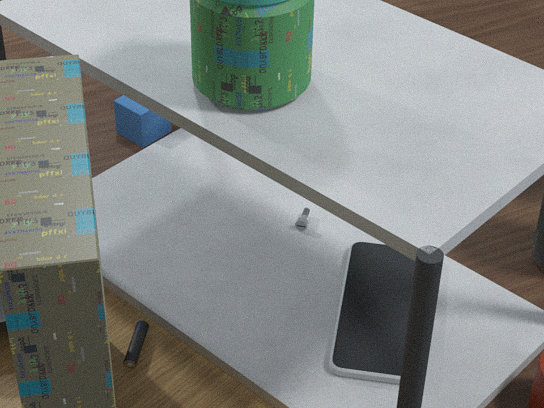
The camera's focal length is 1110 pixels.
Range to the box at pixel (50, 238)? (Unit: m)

0.581m

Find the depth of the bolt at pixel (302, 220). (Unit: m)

0.981m

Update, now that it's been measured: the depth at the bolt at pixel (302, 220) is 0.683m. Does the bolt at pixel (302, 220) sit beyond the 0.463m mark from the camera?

Yes

